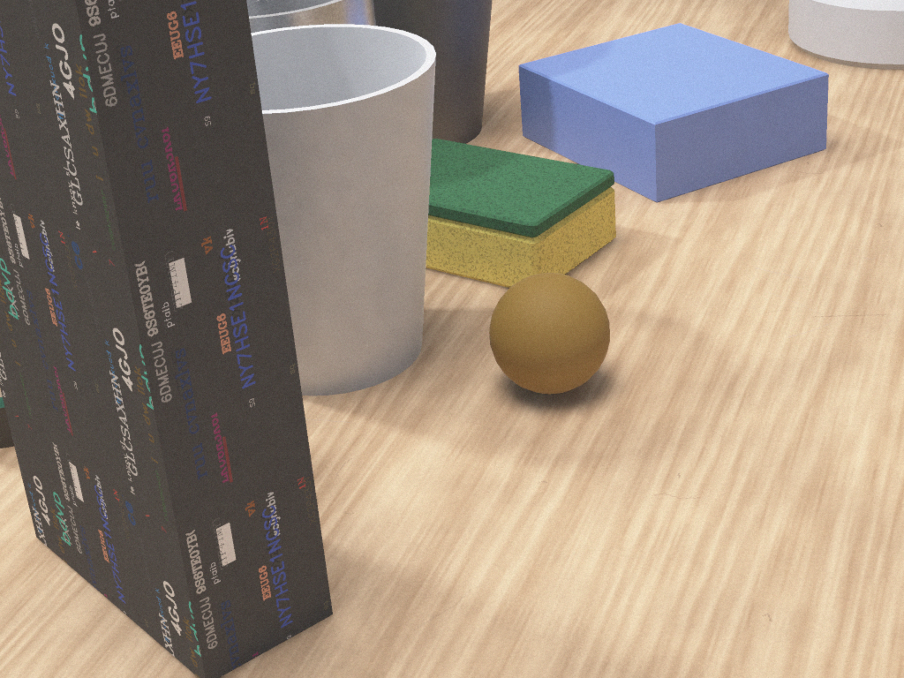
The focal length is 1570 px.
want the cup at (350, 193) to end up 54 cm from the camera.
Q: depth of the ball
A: 49.8 cm.
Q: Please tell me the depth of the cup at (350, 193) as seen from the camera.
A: 49.3 cm.
